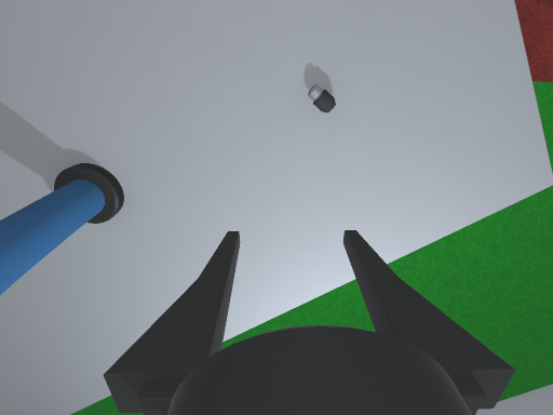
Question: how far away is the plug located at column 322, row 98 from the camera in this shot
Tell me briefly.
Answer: Close to 13.7 inches.

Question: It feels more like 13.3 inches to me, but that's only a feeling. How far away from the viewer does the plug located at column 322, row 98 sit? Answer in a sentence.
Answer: The depth is 13.7 inches.

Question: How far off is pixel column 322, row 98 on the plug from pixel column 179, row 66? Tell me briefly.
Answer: Looks like 7.2 inches.

